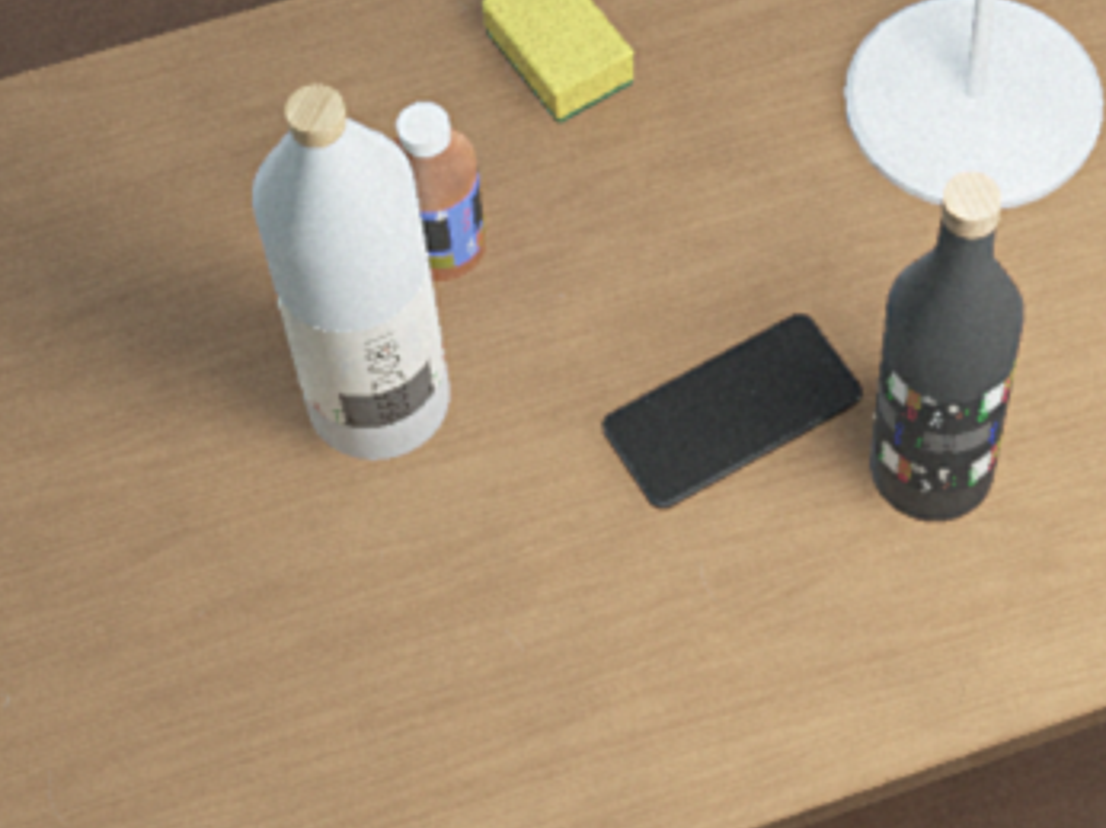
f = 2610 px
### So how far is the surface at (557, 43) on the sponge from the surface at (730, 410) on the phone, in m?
approx 0.28 m

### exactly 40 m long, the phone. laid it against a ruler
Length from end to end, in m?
I think there's been a mix-up: it looks like 0.15 m, not 40 m.

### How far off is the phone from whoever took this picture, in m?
Maybe 1.6 m.

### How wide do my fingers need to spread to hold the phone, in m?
Looks like 0.07 m.

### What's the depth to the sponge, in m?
It's about 1.72 m away.

